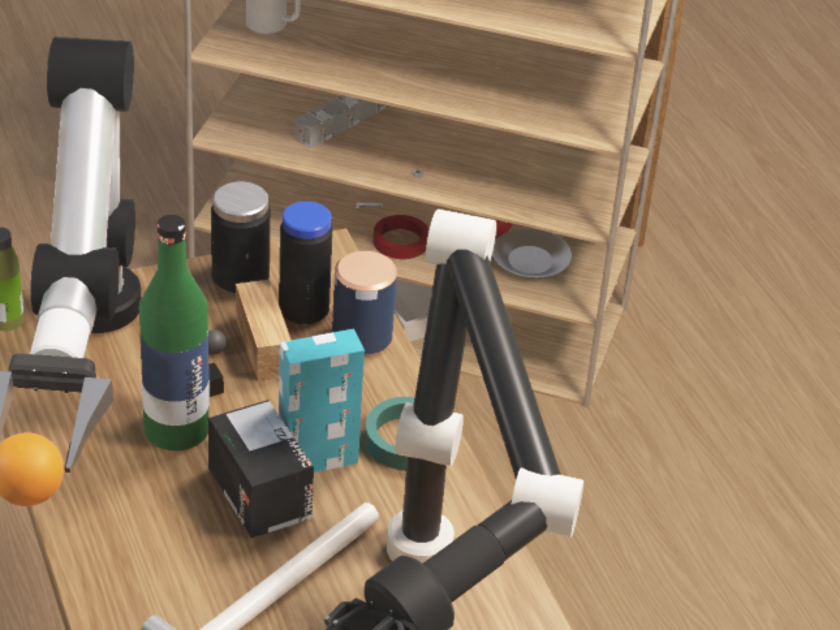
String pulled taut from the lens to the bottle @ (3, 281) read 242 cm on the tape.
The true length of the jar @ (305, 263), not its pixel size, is 15 cm.
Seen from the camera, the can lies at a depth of 237 cm.
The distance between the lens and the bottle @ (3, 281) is 242 cm.
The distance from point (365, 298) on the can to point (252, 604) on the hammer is 44 cm.
